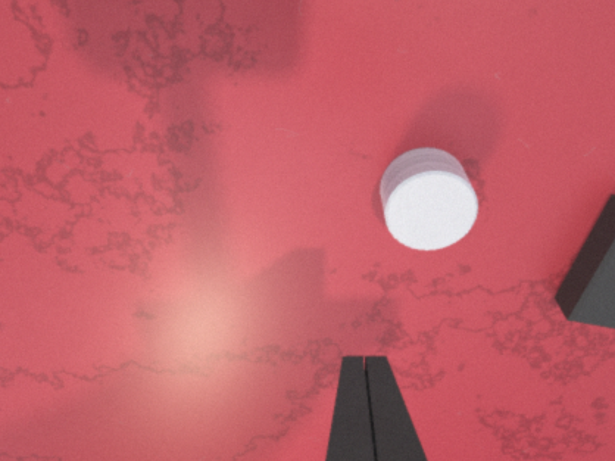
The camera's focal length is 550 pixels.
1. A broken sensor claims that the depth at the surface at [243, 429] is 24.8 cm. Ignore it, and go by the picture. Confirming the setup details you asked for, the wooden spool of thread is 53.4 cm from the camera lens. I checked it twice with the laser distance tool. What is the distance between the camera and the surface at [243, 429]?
Around 29.9 cm.
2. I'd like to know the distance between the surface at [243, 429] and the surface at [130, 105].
Around 18.3 cm.
